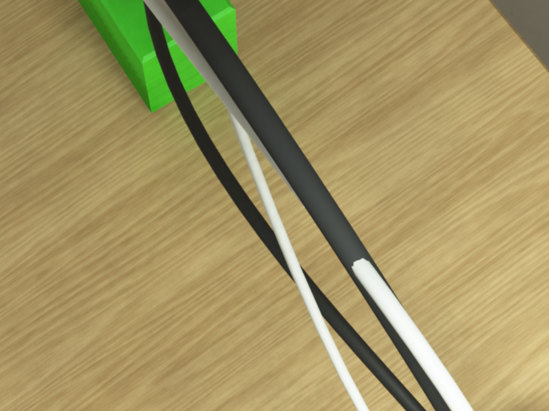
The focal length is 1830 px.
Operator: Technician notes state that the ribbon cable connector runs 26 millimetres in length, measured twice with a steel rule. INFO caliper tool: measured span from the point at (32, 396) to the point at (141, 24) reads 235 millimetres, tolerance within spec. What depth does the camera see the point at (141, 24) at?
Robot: approx. 1081 millimetres
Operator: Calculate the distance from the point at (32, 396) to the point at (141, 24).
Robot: 235 millimetres
